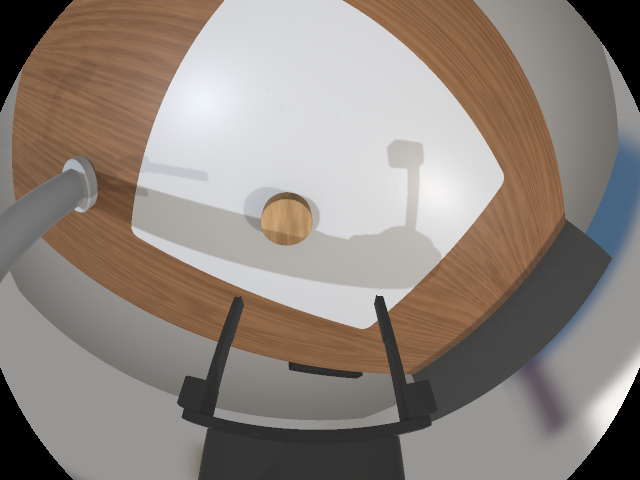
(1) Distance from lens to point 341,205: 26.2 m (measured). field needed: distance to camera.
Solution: Roughly 26.2 centimeters. The 26.2 m figure must have the wrong number or unit.
